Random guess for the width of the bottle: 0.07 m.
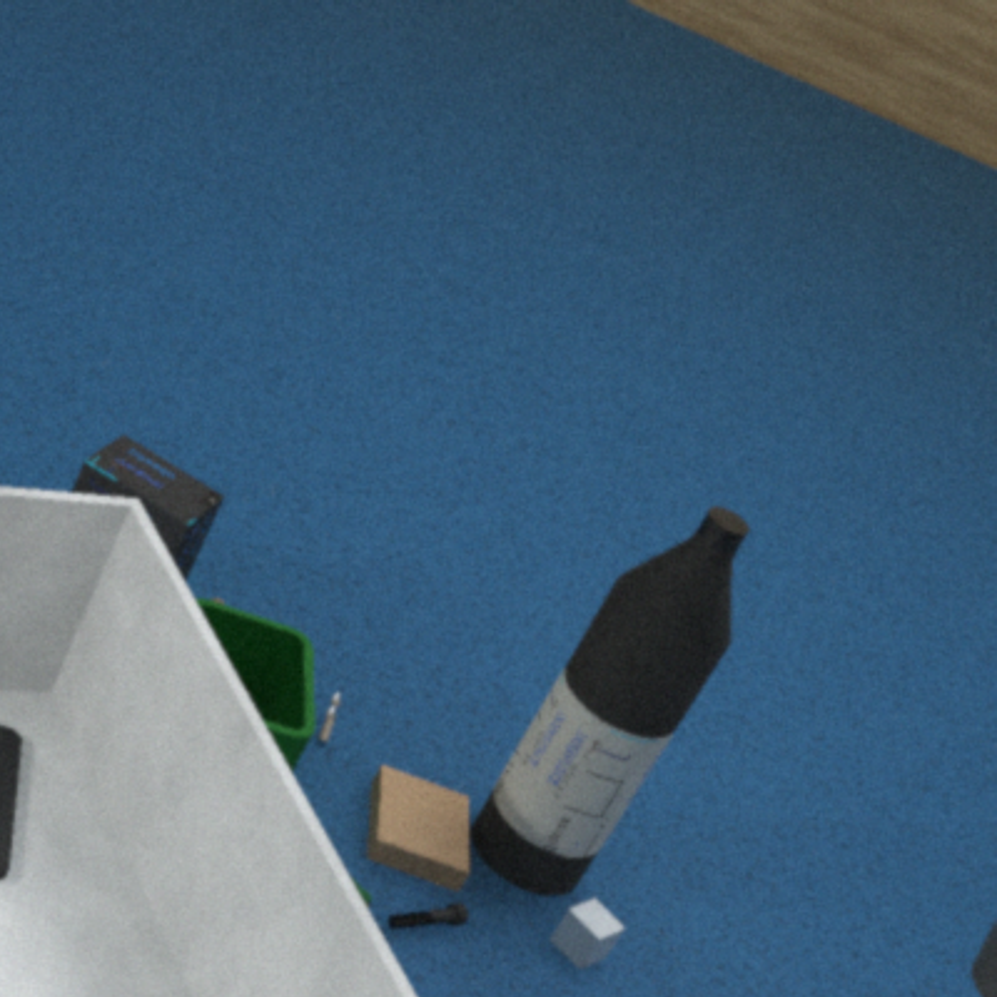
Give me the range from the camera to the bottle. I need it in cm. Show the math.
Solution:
Physical span ~ 8.4 cm
Edges: (568, 664), (674, 731)
Span in the image = sqrt((674 - 568)**2 + (731 - 664)**2) = 125 px
Focal length ~ 2220 px
Distance = focal length * physical span / span in the image = 2220 * 8.4 / 125 = 149.2 cm
